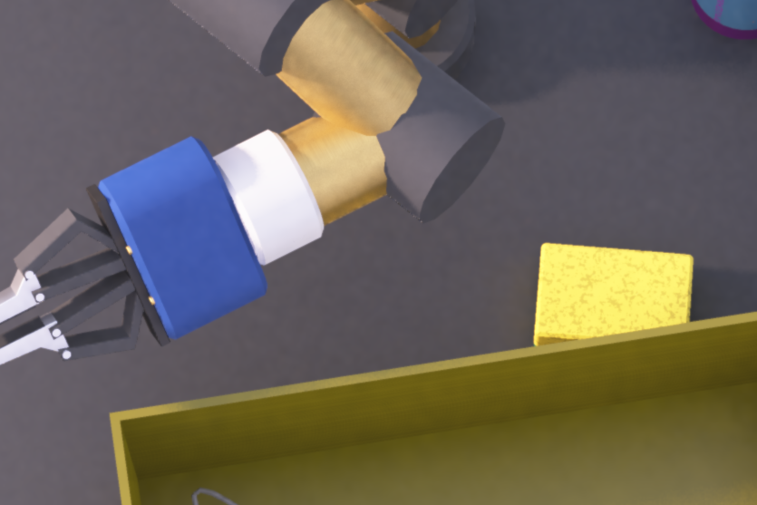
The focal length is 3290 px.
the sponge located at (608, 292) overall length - 0.3 feet
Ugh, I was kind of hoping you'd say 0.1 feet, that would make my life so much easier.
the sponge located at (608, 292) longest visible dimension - 0.3 feet
